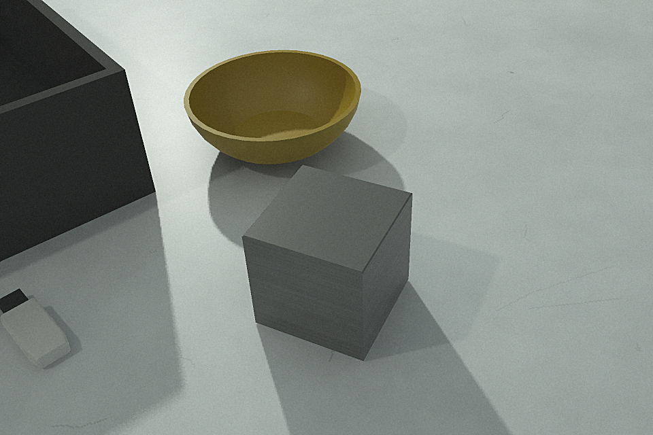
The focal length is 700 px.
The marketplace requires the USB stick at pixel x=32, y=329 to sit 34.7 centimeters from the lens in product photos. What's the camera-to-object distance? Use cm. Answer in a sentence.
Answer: In camera coordinates, the USB stick at pixel x=32, y=329 has a depth of 30.3 centimeters.
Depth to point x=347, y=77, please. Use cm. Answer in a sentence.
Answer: The range from the camera to point x=347, y=77 is 41.4 centimeters.
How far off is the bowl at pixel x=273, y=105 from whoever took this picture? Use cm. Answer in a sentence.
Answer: The camera sees the bowl at pixel x=273, y=105 at a depth of 44 centimeters.
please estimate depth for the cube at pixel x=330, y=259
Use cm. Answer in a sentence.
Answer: The range from the camera to the cube at pixel x=330, y=259 is 26.5 centimeters.
